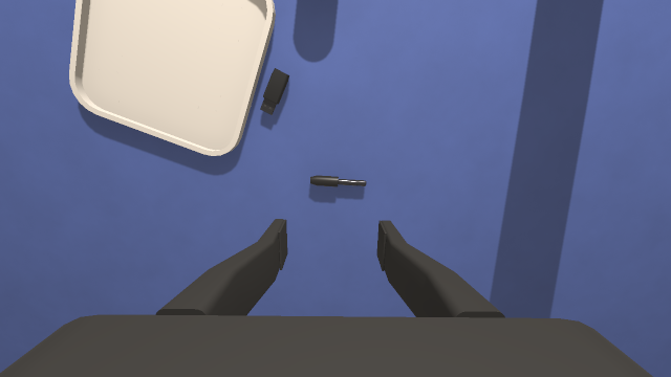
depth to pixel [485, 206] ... 289 mm
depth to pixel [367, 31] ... 238 mm
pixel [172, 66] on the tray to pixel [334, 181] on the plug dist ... 189 mm
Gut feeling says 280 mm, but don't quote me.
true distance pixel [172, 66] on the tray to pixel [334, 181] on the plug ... 189 mm
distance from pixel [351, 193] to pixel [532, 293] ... 267 mm
